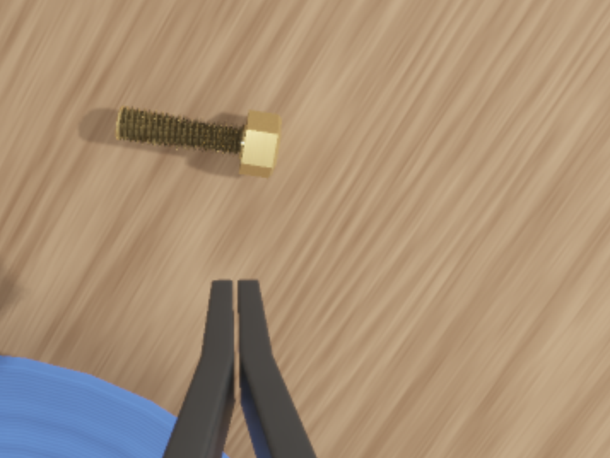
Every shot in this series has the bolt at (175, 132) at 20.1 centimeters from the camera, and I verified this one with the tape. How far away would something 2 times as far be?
40.2 centimeters
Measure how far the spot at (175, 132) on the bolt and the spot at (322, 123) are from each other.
5.1 centimeters
